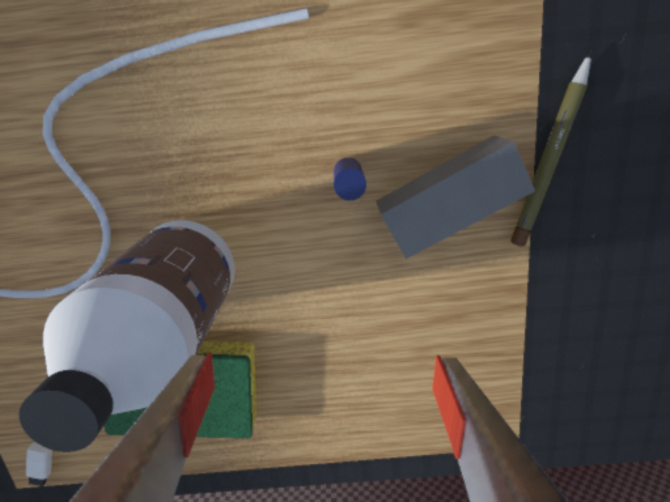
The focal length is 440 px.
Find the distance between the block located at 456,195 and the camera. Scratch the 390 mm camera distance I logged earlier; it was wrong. 267 mm
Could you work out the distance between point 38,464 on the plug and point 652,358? 513 mm
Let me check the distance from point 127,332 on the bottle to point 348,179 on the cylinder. 140 mm
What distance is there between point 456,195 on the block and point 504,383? 180 mm
